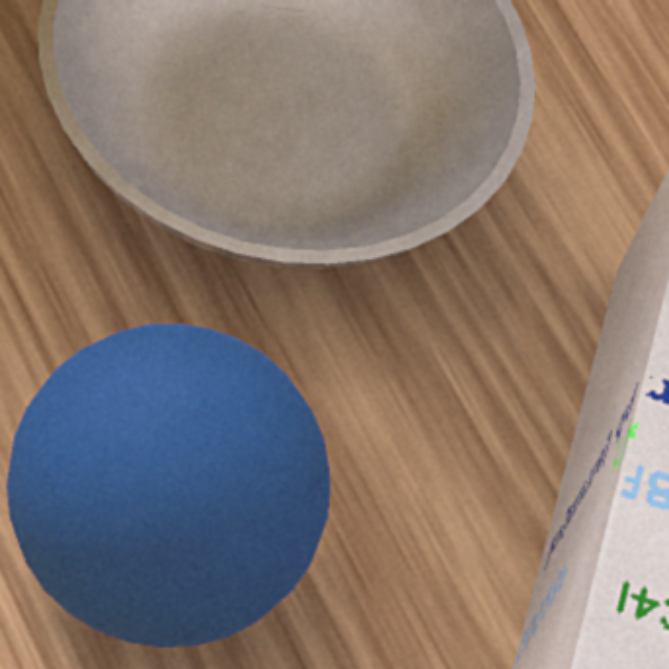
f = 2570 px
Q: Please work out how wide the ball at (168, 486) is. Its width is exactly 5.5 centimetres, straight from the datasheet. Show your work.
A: Physical size ~ 5.5 cm (your figure)
Answer: 5.5 cm
